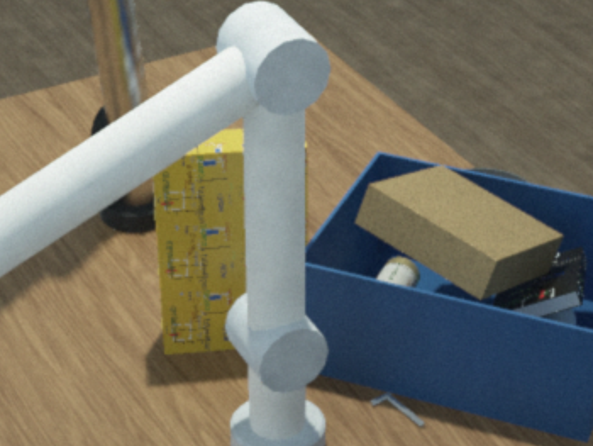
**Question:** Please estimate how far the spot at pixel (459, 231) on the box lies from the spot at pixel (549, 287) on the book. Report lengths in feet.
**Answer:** around 0.5 feet

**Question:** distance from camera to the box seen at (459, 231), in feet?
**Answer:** around 7 feet

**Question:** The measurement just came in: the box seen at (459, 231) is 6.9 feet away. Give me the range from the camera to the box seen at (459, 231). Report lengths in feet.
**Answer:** 6.9 feet

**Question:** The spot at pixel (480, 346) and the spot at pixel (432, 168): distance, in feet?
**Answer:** around 1 foot

